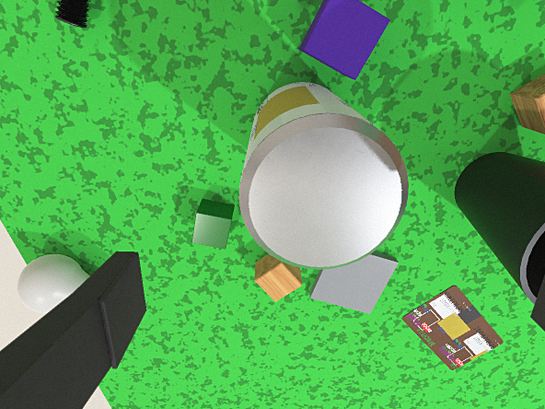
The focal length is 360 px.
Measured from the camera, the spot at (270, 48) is 8.9 inches away.
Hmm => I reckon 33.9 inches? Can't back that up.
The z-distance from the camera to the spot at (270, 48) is 8.9 inches.
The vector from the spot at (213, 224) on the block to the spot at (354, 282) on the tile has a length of 5 inches.
